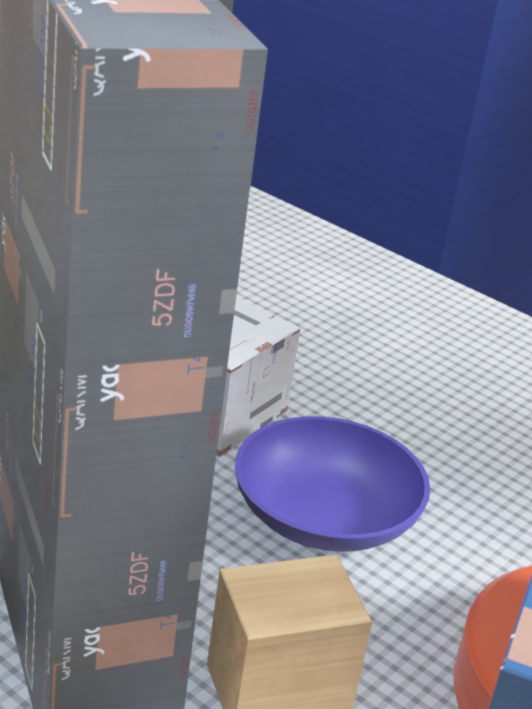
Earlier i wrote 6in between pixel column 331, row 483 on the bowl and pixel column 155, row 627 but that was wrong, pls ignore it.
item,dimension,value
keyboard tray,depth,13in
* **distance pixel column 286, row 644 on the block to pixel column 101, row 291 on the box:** 7in
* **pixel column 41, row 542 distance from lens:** 19in
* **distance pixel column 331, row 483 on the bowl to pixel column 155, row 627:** 8in
